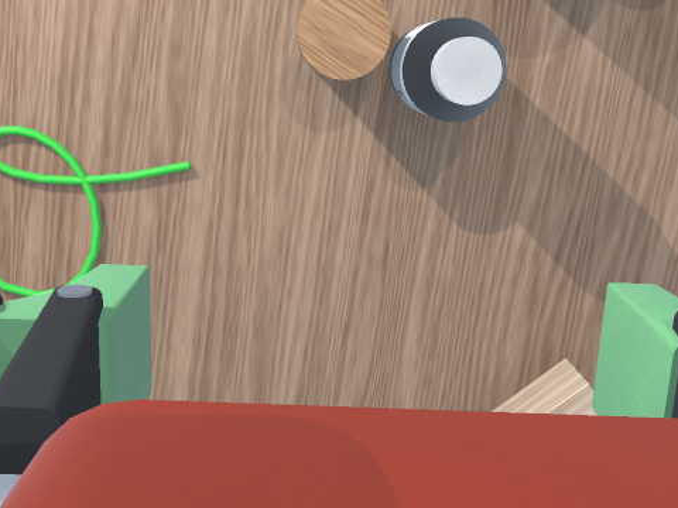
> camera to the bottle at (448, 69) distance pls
Close to 376mm.
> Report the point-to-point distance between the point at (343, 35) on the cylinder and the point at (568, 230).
Approximately 186mm.
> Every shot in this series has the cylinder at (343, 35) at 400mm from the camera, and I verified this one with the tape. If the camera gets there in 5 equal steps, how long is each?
That would be 80mm.
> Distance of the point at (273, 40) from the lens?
456mm from the camera.
